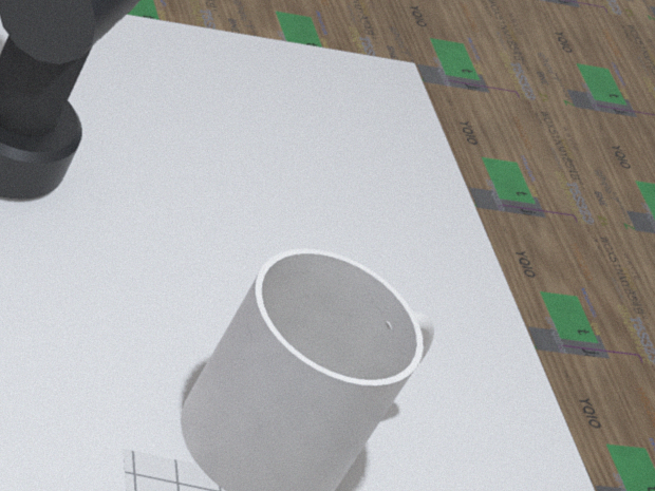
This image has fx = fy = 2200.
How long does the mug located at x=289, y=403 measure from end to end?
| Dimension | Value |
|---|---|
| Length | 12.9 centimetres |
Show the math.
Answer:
Physical span = 12.9 cm (given)
Answer: 12.9 cm
